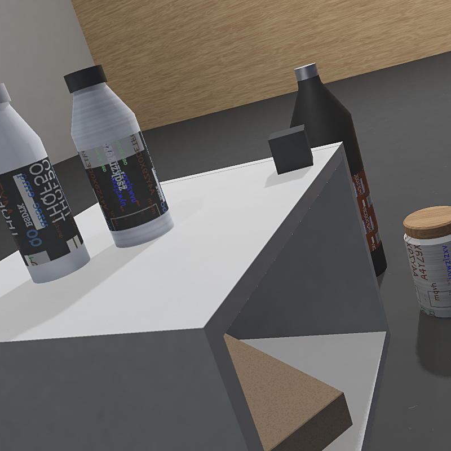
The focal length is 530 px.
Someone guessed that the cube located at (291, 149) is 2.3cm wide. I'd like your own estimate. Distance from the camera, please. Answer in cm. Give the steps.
Real span ≈ 3.6 cm
Endpoints: (272, 154), (309, 144)
Span in the image = √((309 − 272)² + (154 − 144)²) = 38 px
Distance from the camera = focal length × real span / span in the image = 530 × 3.6 / 38 = 50.2 cm
